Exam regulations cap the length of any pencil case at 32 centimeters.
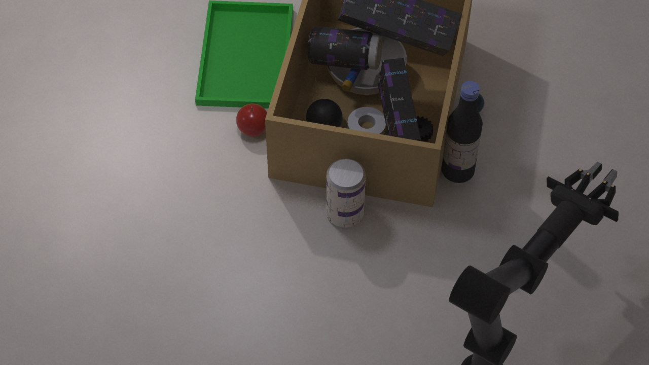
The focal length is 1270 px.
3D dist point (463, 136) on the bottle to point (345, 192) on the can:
23 centimeters
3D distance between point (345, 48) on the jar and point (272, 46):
21 centimeters
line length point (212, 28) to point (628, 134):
82 centimeters
